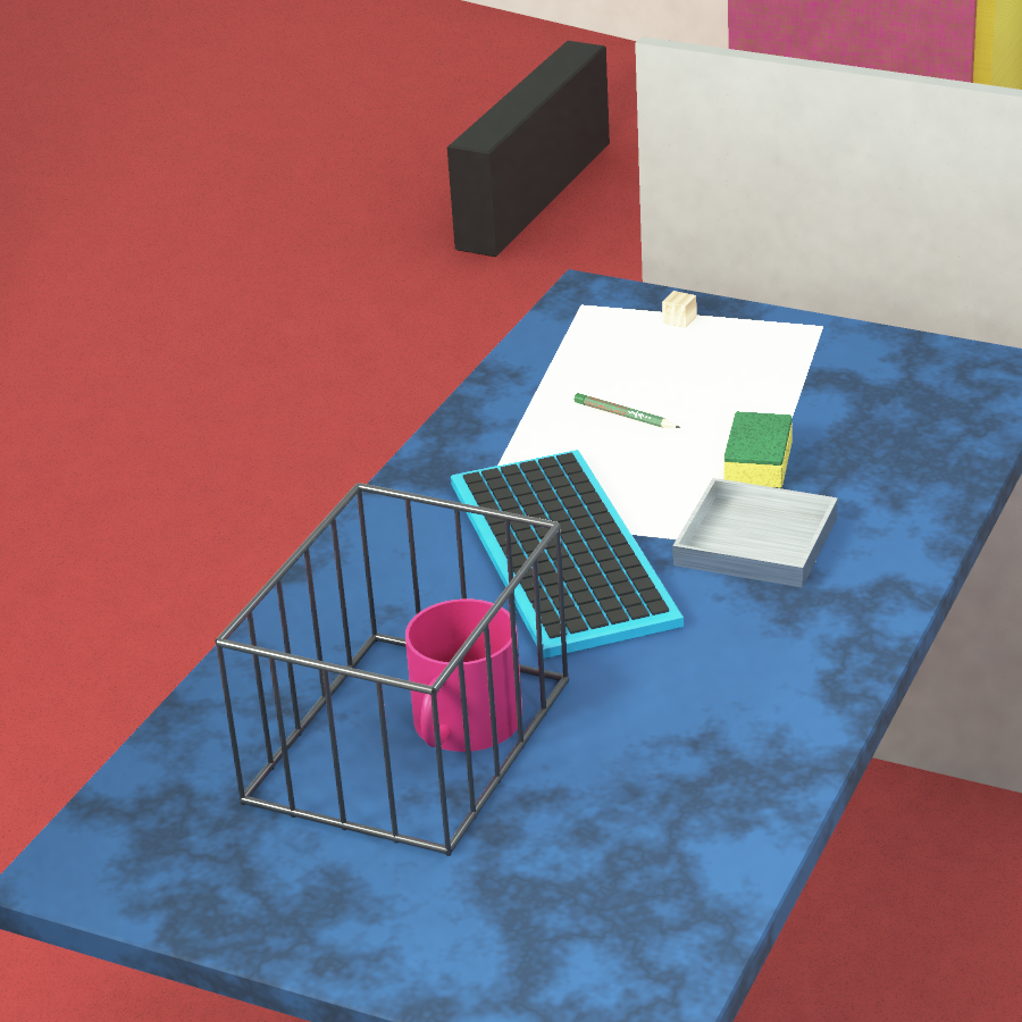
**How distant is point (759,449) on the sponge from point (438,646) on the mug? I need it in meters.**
Somewhere around 0.44 m.

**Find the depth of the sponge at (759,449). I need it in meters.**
That's 2.31 m.

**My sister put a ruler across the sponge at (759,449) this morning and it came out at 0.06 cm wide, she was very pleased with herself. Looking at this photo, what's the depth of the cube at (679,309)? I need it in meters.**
The camera is 2.57 m from the cube at (679,309).

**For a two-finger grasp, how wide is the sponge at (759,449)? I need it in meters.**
That 0.06 cm doesn't fit this picture. I'd estimate 0.06 m.

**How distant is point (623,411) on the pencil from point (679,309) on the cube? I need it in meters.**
Somewhere around 0.2 m.

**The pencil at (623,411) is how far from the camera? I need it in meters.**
The camera is 2.42 m from the pencil at (623,411).

